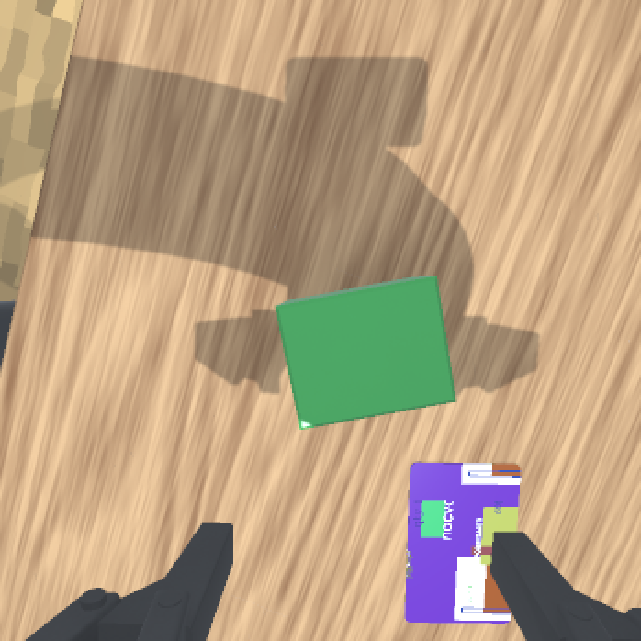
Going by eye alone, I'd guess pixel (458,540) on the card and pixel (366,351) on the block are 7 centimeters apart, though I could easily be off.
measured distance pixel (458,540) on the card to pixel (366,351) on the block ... 12.3 centimeters
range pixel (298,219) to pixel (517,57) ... 11.7 centimeters
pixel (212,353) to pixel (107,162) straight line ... 9.7 centimeters
